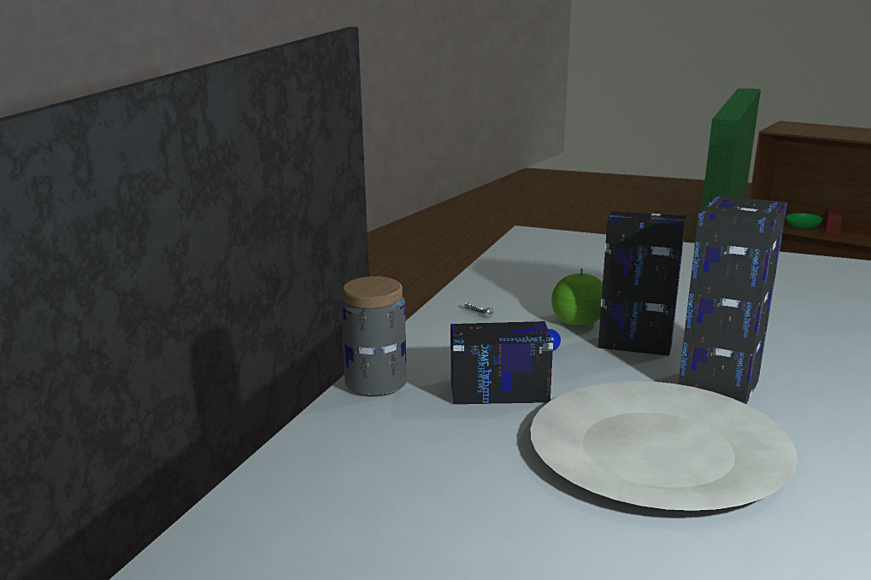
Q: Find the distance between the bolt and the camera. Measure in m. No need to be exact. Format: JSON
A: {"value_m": 1.32}
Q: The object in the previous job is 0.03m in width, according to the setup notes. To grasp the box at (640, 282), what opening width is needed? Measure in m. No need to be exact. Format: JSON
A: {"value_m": 0.09}
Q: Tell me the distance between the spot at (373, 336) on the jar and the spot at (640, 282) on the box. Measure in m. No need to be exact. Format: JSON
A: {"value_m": 0.35}
